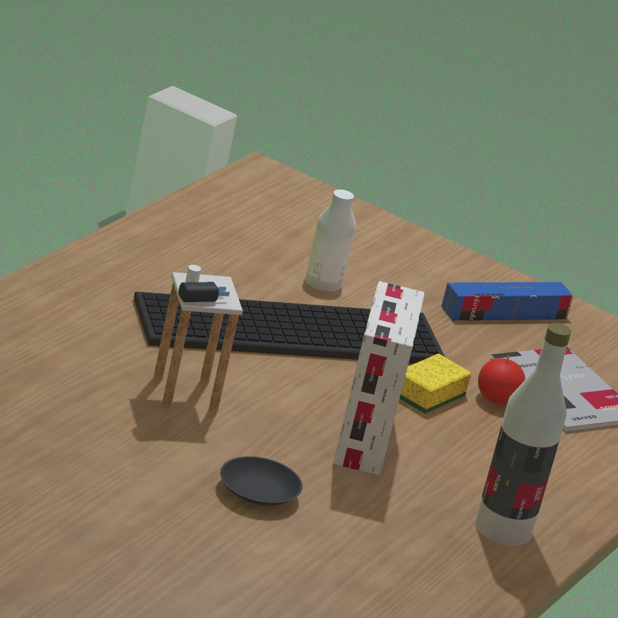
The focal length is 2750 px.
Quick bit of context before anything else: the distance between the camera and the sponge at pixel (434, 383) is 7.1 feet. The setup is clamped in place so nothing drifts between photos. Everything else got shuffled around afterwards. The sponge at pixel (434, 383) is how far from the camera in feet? 7.1 feet.
